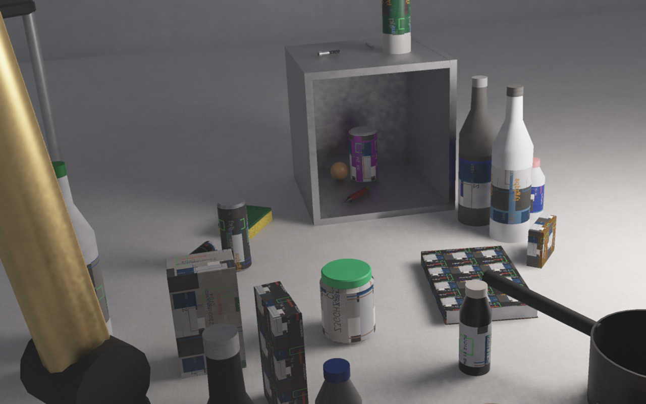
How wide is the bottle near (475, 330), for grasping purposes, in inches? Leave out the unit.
1.7
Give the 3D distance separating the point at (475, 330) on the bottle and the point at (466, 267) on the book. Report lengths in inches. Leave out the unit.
11.4
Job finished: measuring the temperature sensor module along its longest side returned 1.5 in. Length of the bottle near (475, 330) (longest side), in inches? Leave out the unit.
5.5
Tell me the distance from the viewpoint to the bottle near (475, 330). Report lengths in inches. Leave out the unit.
40.5
